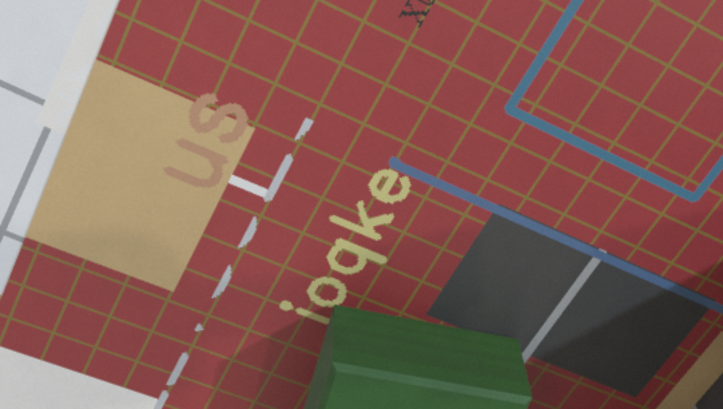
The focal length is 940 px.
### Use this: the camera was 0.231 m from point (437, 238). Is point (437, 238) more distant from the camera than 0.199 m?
yep

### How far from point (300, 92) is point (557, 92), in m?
Straight line: 0.059 m.

